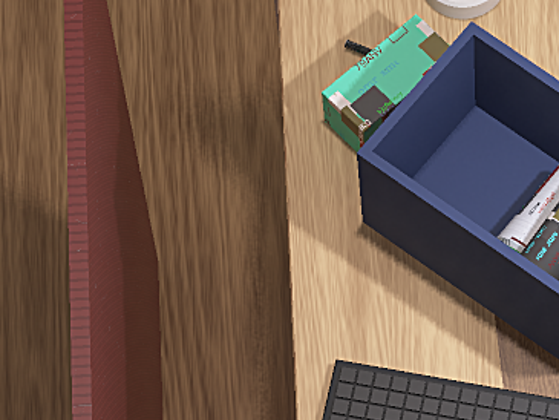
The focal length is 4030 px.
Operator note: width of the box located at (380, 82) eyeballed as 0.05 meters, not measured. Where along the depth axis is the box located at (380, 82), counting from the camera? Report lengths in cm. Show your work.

Physical size ≈ 6.5 cm
Endpoints: (361, 59), (403, 98)
Size in pixels = √((403 - 361)² + (98 - 59)²) = 57 px
Distance from the camera = focal length · physical size / size in pixels = 4030 · 6.5 / 57 = 459.6 cm
